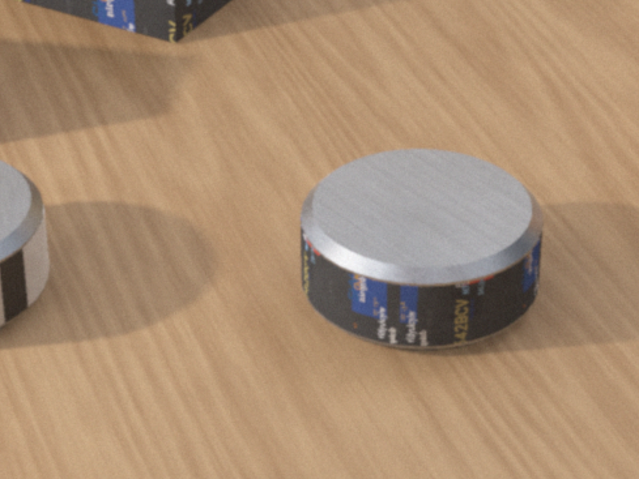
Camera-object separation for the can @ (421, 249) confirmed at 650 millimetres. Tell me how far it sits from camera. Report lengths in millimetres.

The camera is 650 millimetres from the can @ (421, 249).

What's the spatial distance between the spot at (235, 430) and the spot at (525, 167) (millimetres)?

It comes to 177 millimetres.

